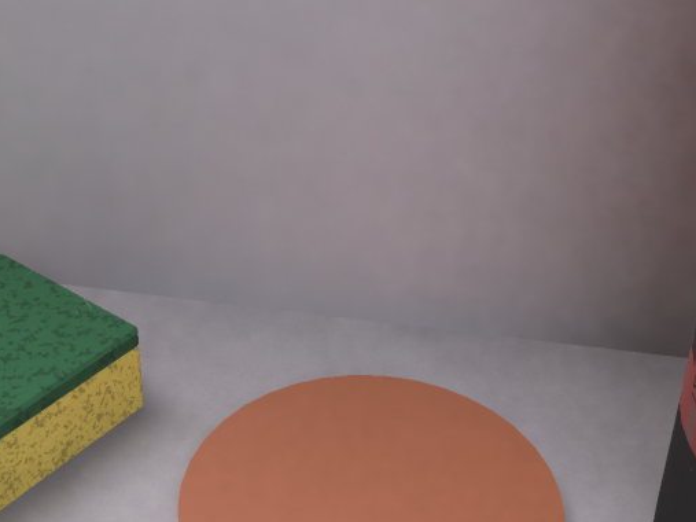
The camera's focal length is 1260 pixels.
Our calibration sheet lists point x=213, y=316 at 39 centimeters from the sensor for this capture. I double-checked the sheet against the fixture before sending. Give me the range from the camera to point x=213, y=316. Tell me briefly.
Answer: 39 centimeters.
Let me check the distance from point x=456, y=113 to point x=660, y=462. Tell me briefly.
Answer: Straight line: 10.9 centimeters.
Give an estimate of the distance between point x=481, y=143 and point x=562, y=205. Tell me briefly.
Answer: 3 centimeters
